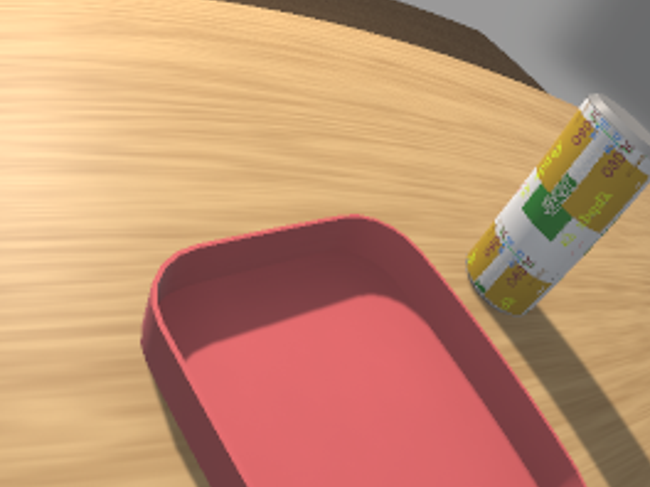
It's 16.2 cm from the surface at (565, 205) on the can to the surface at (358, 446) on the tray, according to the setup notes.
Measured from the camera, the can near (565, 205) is 25.8 cm away.
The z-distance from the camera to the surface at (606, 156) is 23.6 cm.
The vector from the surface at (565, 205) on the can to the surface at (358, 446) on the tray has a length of 16.2 cm.
